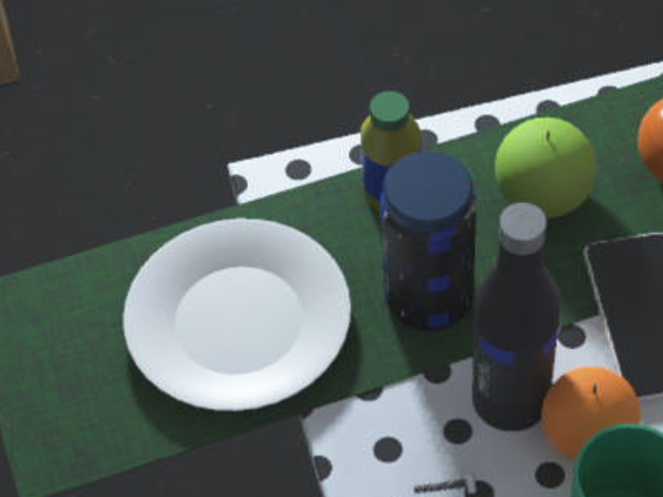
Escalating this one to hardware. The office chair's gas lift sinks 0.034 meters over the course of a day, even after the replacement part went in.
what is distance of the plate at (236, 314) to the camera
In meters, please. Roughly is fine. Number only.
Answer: 1.4
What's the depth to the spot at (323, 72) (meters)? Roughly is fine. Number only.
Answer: 2.6
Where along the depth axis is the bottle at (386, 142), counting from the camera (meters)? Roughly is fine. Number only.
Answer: 1.4
